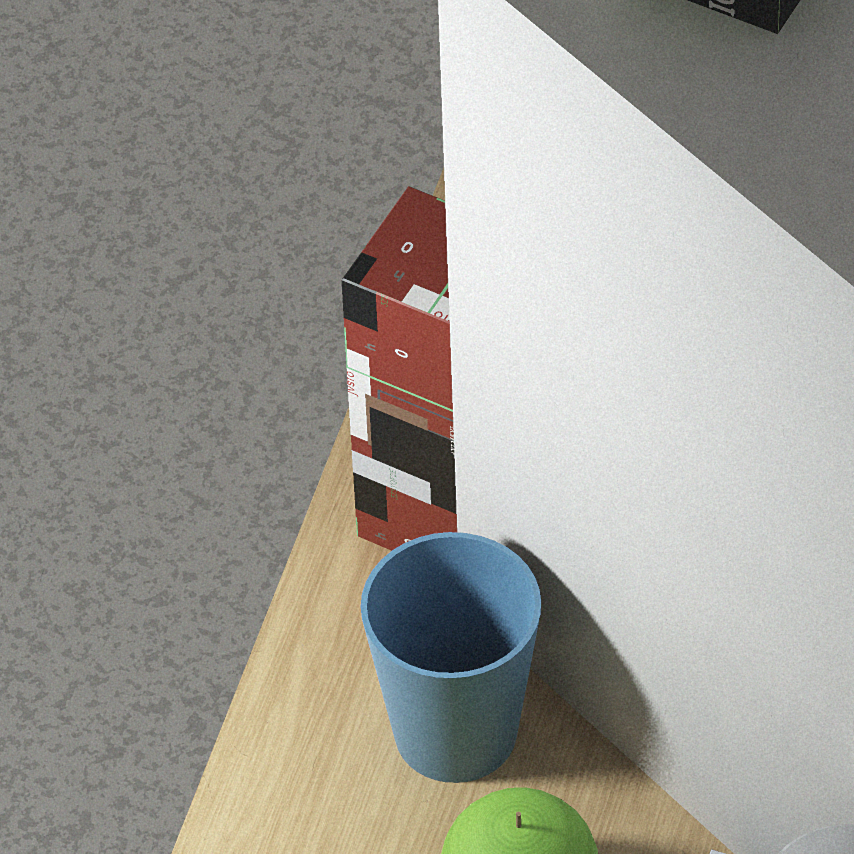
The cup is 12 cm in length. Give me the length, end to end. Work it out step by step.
Real size: about 12.0 cm (as stated)
No estimate is needed, so the answer is 12.0 cm.
